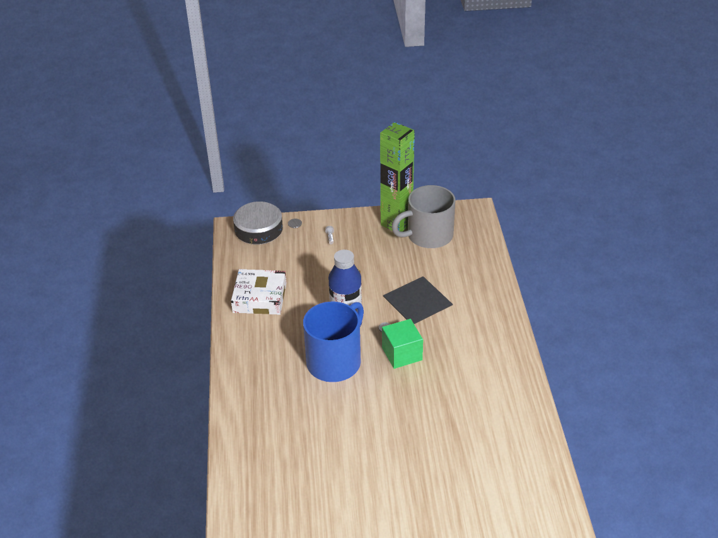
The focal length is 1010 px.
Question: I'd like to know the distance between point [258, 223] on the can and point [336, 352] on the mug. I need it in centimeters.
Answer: 37 cm

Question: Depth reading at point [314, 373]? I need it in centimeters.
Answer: 152 cm

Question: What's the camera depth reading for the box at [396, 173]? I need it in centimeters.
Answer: 169 cm

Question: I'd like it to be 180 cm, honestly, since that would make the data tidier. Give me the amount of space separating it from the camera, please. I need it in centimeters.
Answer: 169 cm

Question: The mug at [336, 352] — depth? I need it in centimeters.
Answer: 148 cm

